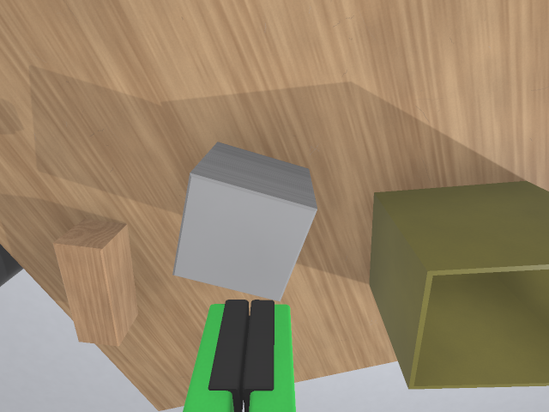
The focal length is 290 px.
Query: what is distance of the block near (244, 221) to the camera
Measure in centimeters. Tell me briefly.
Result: The z-distance from the camera to the block near (244, 221) is 13.9 cm.
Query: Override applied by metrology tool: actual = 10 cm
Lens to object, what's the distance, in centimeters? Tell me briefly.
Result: The range from the camera to the block near (244, 221) is 10 cm.
